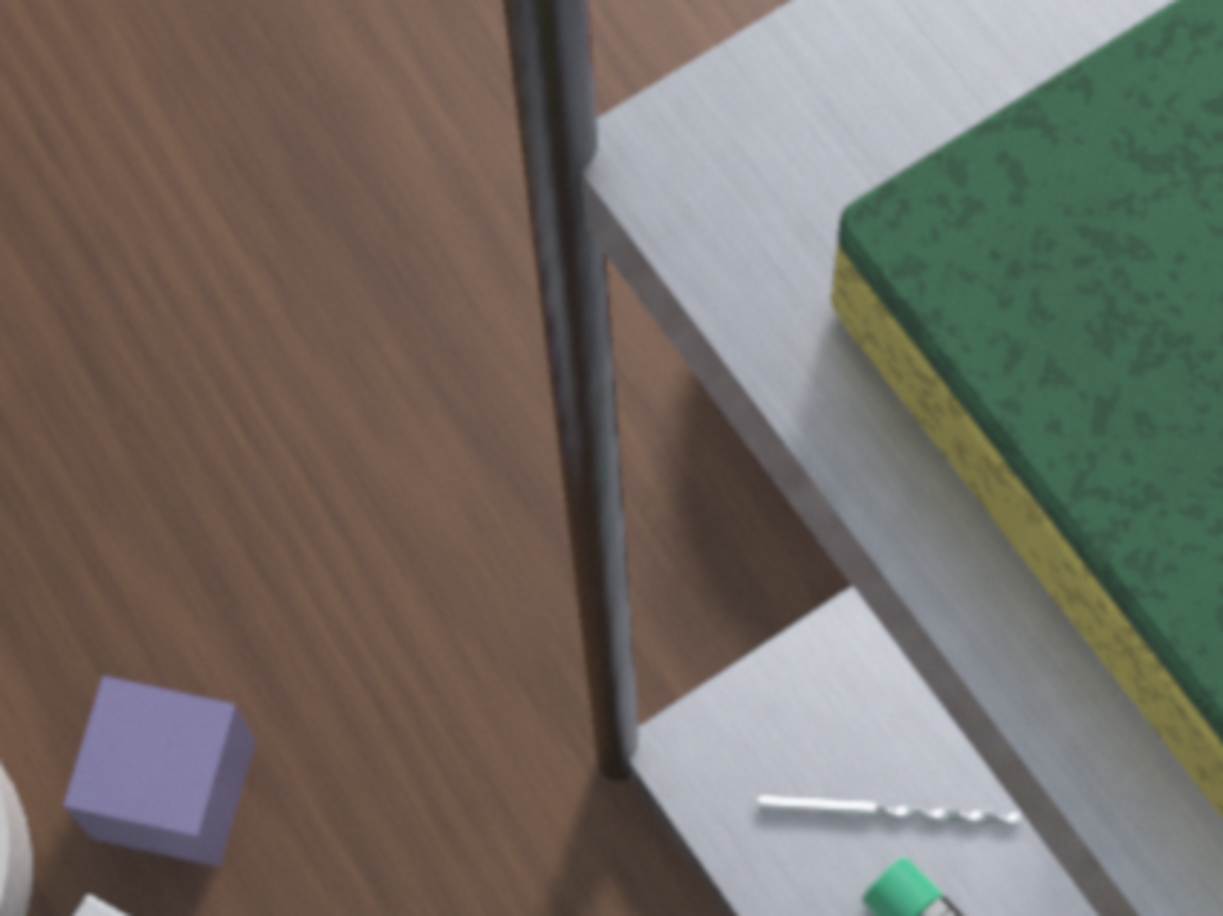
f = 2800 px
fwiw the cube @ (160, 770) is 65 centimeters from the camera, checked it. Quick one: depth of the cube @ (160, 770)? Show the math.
Depth ≈ 65.0 cm (from the question)
Answer: 65.0 cm
